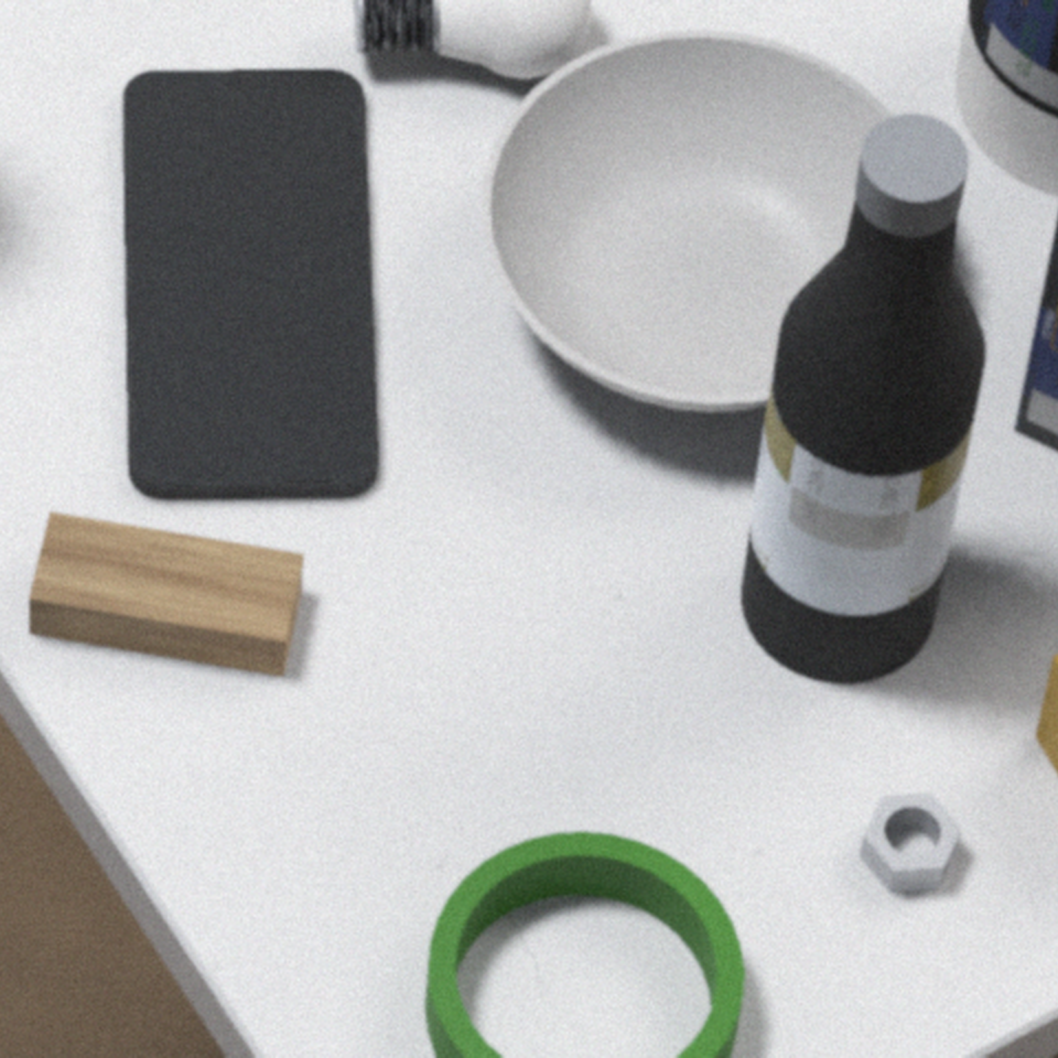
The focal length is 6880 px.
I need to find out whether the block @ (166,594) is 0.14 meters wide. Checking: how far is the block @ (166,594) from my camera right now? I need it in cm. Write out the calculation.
True size ≈ 3.8 cm
Opposite edges: (155, 655), (175, 531)
Size in pixels = √((175 − 155)² + (655 − 531)²) = 126 px
Distance = focal length × true size / size in pixels = 6880 × 3.8 / 126 = 207.5 cm
